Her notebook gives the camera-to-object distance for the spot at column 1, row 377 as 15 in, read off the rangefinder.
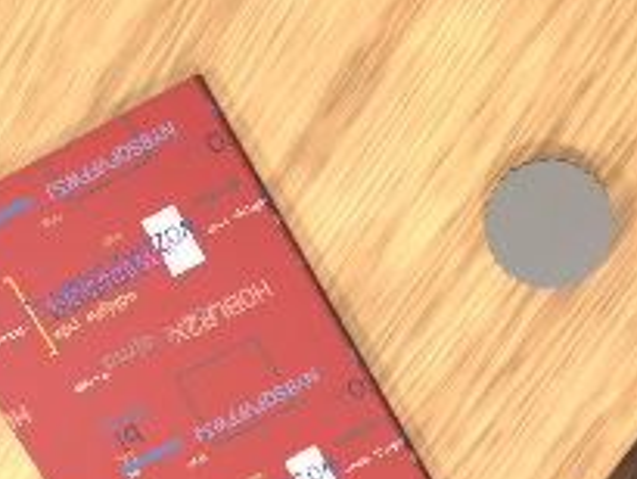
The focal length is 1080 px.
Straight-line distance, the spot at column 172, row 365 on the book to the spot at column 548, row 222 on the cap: 5.2 in.
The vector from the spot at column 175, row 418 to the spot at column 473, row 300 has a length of 4.2 in.
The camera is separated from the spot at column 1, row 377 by 15 in.
